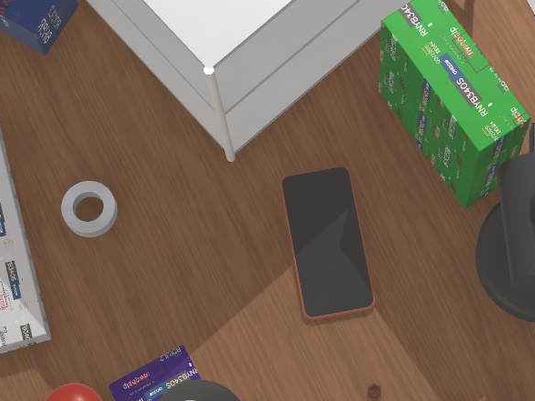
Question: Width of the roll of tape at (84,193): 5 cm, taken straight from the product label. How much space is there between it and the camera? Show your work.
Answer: Physical size: about 5.0 cm (given)
Edge pixels: (66, 220), (113, 197)
Size in pixels = sqrt((113 - 66)^2 + (220 - 197)^2) = 52 px
Focal length: about 1630 px
Distance from the camera = focal length * physical size / size in pixels = 1630 * 5.0 / 52 = 156.7 cm
